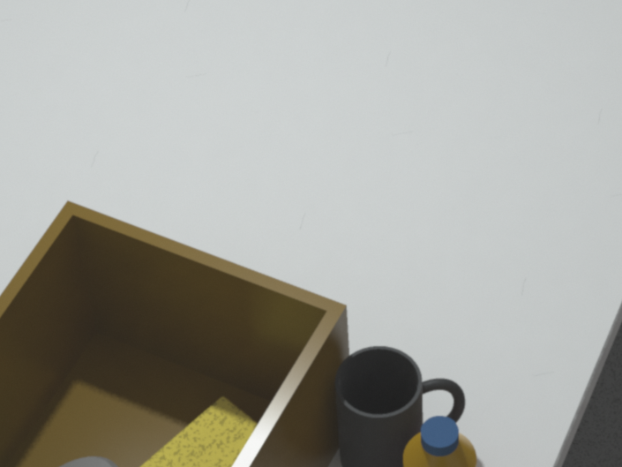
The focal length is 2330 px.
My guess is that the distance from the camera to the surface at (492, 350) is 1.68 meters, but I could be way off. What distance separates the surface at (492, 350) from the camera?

2.04 meters.

